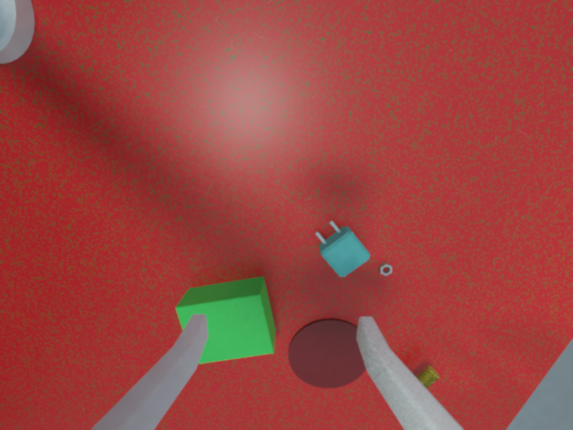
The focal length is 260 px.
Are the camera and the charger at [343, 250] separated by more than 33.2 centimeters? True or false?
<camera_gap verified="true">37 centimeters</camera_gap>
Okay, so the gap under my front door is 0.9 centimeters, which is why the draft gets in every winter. True.
